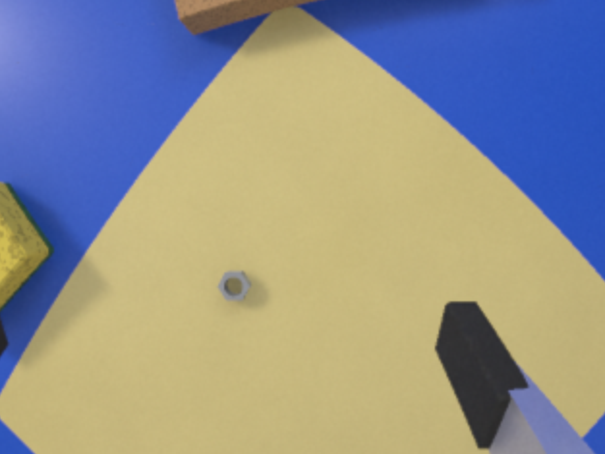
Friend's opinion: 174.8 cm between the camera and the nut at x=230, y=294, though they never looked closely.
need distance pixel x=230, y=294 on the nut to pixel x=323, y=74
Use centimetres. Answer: The straight-line distance between pixel x=230, y=294 on the nut and pixel x=323, y=74 is 13.7 cm.
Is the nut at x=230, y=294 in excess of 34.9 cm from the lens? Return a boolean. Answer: False
